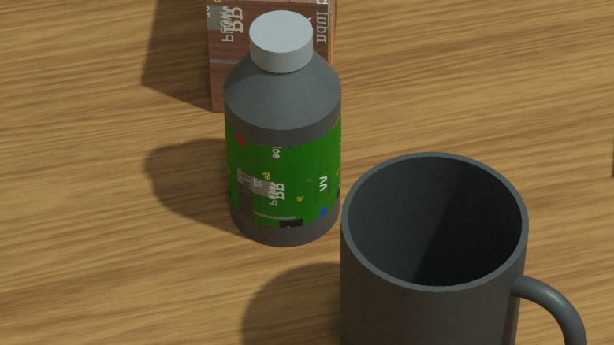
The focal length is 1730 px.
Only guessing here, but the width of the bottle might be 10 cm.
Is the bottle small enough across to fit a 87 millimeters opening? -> Yes.
